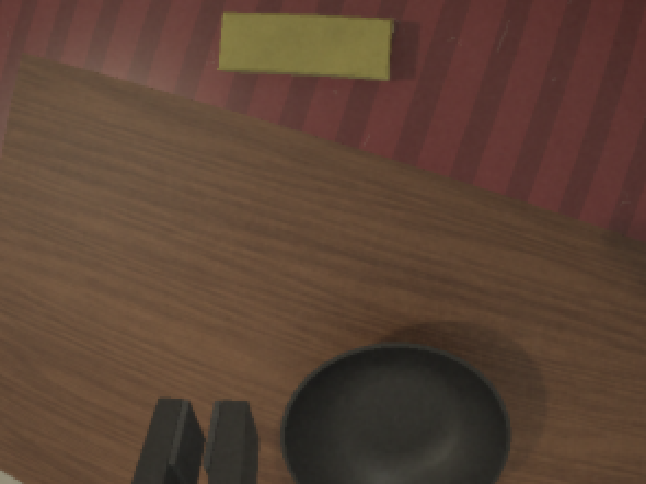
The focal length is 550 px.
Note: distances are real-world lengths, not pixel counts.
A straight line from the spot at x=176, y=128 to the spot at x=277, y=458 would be 0.26 metres long.
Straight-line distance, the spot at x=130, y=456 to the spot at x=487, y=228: 0.346 metres.
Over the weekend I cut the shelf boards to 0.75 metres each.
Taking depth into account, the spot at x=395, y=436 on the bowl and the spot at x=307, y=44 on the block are 0.28 metres apart.
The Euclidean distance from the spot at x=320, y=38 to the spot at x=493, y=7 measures 0.115 metres.
